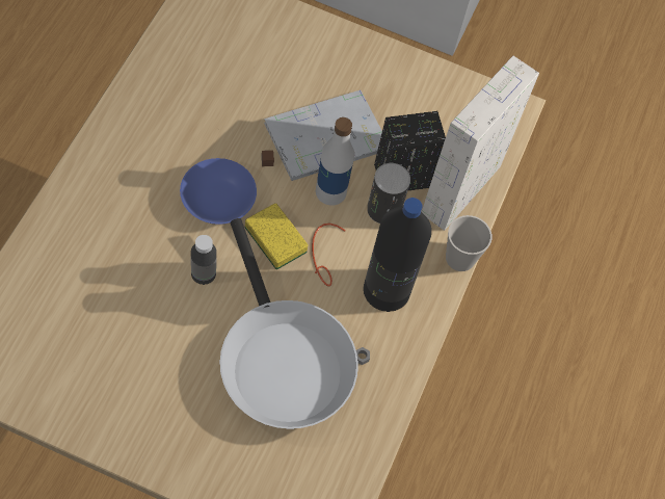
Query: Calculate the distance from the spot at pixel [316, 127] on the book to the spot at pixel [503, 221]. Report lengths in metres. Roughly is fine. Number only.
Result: 1.1
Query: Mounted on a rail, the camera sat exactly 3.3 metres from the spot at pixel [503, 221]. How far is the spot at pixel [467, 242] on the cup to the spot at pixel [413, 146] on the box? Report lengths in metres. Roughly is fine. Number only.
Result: 0.2
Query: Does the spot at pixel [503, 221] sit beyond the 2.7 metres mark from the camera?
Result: yes
